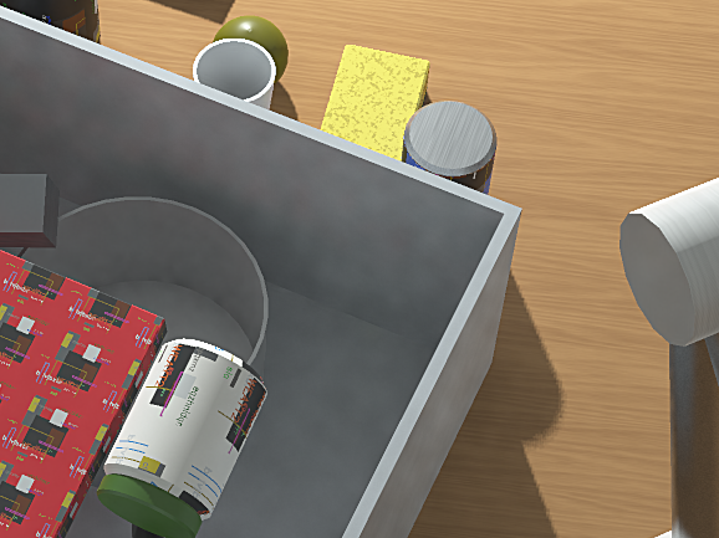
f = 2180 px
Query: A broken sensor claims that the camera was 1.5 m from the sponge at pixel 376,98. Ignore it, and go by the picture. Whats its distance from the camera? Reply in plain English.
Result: The depth at the sponge at pixel 376,98 is 1.83 m.
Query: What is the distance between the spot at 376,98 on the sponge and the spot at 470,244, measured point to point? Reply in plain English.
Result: The vector from the spot at 376,98 on the sponge to the spot at 470,244 has a length of 0.27 m.
